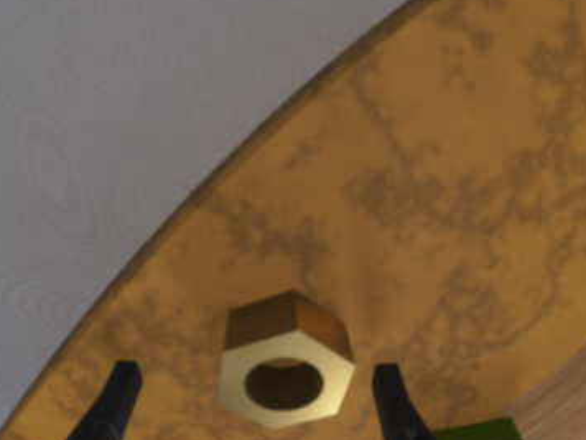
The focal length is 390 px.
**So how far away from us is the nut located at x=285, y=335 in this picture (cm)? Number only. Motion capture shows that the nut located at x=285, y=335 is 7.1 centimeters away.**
7.1

